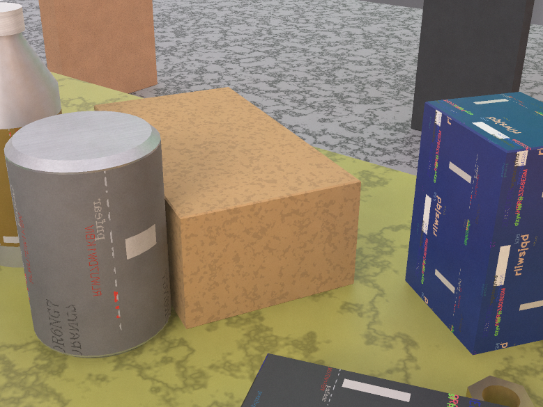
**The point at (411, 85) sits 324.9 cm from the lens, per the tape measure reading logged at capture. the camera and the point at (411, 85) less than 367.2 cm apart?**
yes

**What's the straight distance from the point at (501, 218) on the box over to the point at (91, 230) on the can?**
18.9 cm

